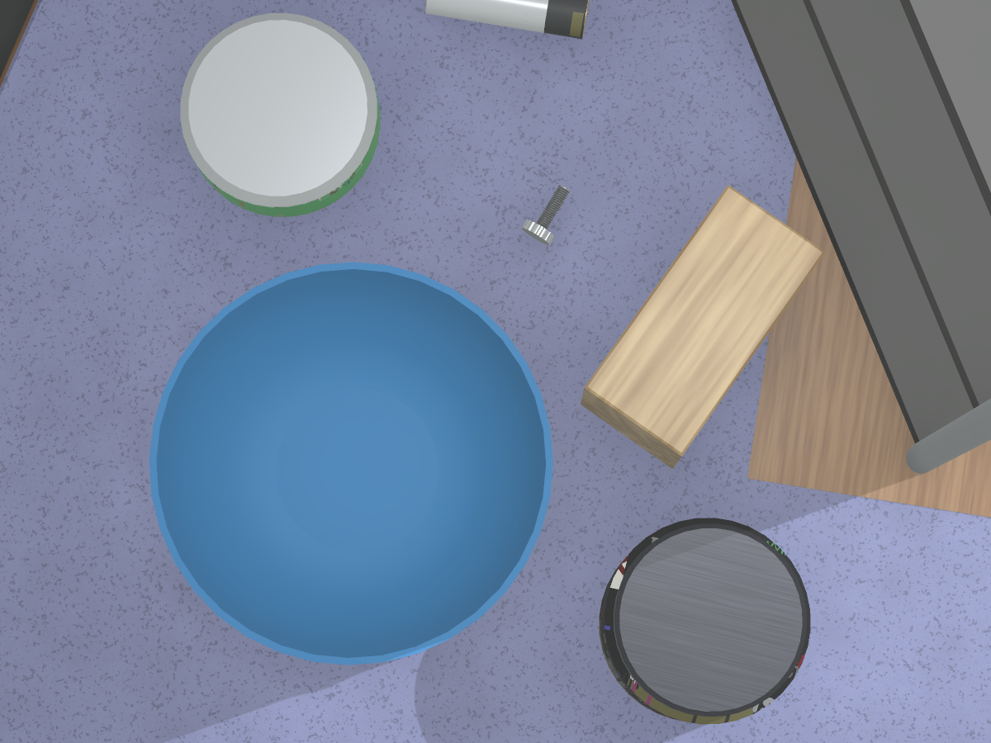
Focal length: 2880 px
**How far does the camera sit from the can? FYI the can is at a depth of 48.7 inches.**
48.7 inches.

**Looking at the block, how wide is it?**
1.9 inches.

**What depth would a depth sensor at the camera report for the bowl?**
49.3 inches.

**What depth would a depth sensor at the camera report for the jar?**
44.9 inches.

